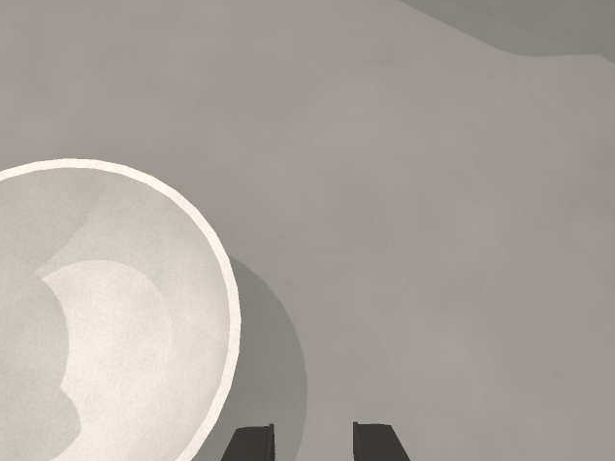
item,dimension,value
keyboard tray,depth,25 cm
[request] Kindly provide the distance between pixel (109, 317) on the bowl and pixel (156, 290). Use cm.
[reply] 1.8 cm
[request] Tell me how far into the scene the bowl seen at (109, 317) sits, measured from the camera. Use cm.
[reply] 16.1 cm
